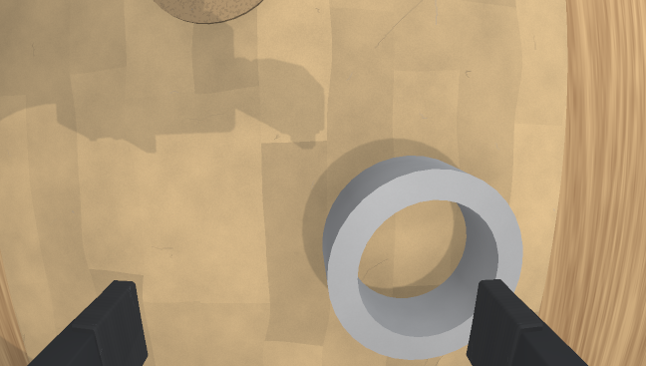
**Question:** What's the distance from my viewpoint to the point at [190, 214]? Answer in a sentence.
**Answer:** It's about 24.6 cm away.

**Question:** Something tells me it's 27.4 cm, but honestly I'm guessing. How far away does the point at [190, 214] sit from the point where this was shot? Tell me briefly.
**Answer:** Around 24.6 cm.

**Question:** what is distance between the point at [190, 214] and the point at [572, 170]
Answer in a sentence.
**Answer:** My estimate is 24.9 cm.

